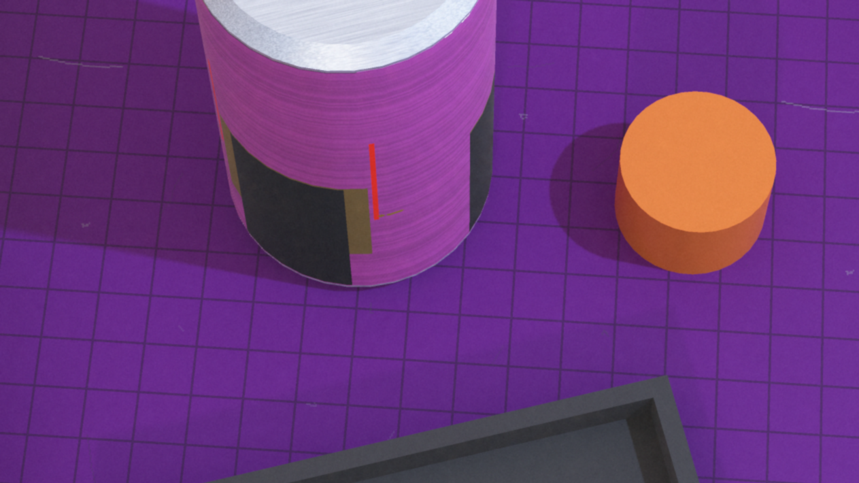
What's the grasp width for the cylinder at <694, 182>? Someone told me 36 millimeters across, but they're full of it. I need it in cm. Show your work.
Distance from the camera ≈ 65.0 cm
Edge pixels: (619, 164), (768, 201)
Size in the image = √((768 - 619)² + (201 - 164)²) = 154 px
Focal length ≈ 2700 px
True size = distance from the camera × size in the image / focal length = 65.0 × 154 / 2700 = 3.7 cm
